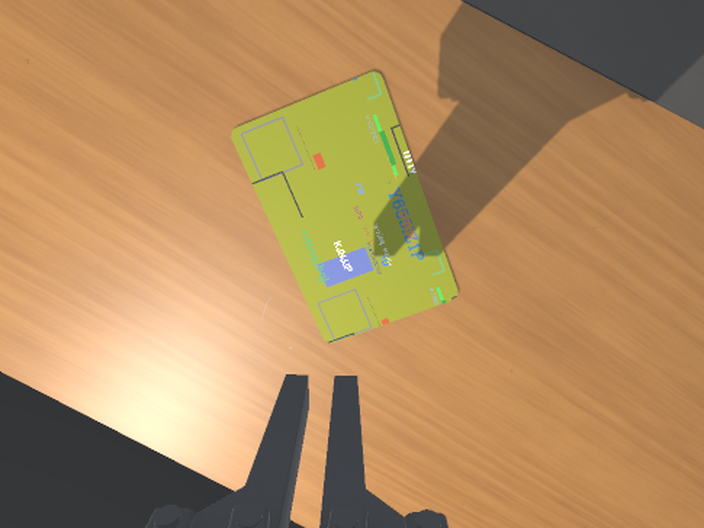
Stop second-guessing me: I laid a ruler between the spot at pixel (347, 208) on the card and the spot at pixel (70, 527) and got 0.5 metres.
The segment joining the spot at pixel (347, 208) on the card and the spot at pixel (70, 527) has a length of 0.5 metres.
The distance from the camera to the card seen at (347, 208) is 0.17 metres.
